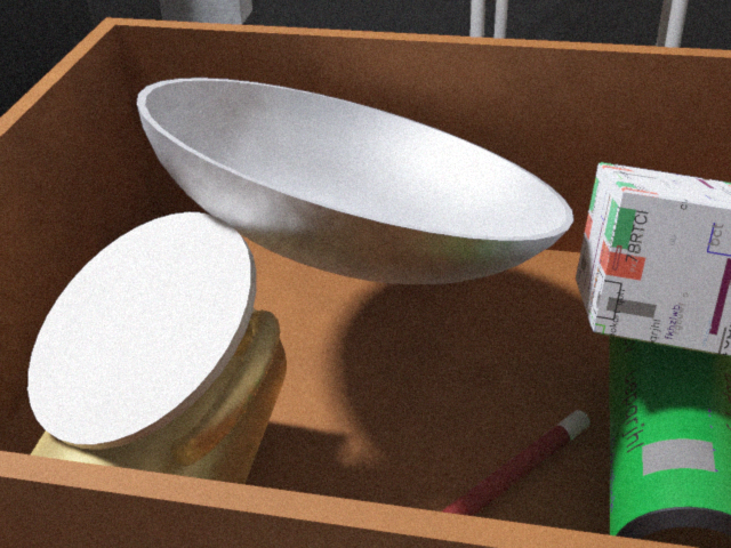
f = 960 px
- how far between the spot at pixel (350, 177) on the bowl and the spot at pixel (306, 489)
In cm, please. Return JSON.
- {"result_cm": 14.9}
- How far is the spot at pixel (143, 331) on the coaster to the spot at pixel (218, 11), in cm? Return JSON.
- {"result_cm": 237.7}
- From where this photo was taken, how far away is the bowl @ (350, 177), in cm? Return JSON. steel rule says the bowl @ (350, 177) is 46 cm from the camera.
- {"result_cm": 46}
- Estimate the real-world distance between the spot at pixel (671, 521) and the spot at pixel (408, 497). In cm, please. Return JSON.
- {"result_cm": 11.2}
